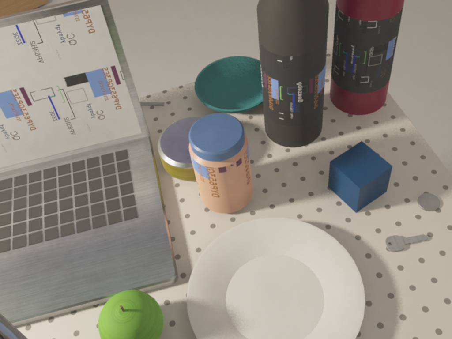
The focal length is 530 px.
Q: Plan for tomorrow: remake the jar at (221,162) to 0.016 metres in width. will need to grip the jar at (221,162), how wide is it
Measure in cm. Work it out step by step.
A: Depth: about 57.0 cm
Opposite edges: (194, 170), (249, 156)
Size in the image = sqrt((249 - 194)^2 + (170 - 156)^2) = 57 px
Physical size = depth * size in the image / focal length = 57.0 * 57 / 530 = 6.1 cm
